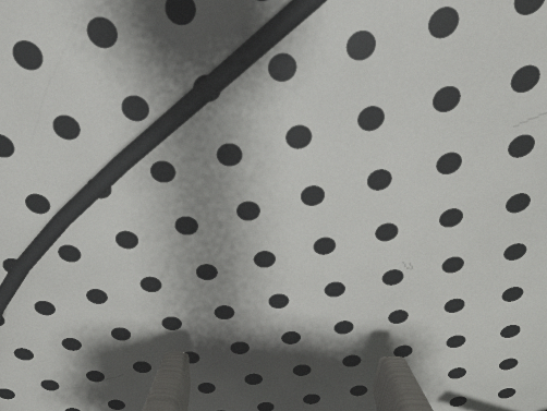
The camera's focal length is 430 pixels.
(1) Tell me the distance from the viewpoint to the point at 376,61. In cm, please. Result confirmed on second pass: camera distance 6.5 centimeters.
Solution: 6.5 centimeters.
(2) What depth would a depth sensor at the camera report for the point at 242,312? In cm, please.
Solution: 9.3 centimeters.
